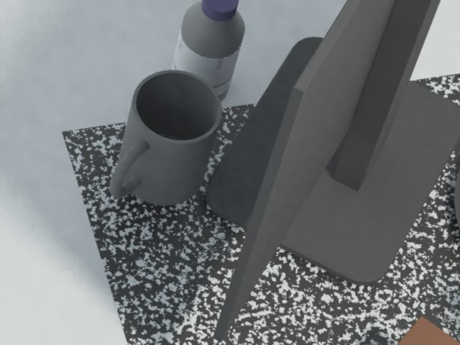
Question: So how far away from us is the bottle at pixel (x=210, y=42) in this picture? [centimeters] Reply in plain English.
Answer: I'd estimate 195 centimetres.

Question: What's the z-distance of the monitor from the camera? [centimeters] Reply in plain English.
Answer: Maybe 196 centimetres.

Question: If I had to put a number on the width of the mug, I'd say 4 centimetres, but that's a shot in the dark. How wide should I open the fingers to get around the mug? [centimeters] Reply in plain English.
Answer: roughly 7 centimetres

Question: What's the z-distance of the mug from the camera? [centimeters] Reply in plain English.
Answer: Estimated at 190 centimetres.

